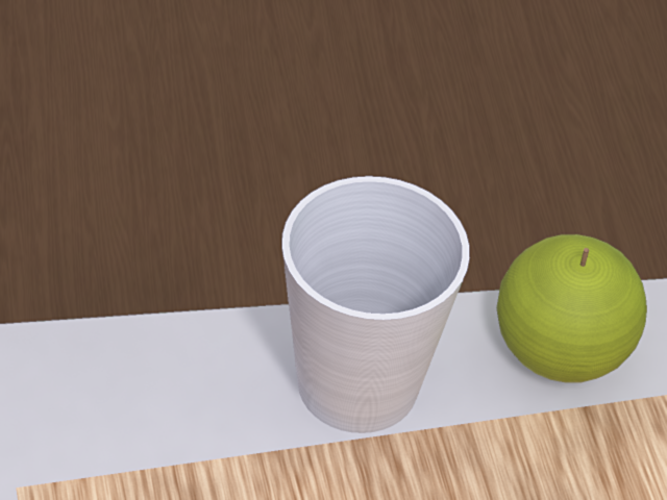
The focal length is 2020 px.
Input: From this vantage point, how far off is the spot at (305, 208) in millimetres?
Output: 885 mm.
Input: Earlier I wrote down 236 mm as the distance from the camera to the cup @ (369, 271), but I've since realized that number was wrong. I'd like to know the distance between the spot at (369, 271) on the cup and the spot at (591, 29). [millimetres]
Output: 1467 mm.
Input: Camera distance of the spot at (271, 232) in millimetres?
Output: 2110 mm.
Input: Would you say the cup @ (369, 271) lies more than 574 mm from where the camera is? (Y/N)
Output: Y.
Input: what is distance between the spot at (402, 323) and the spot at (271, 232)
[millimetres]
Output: 1264 mm.
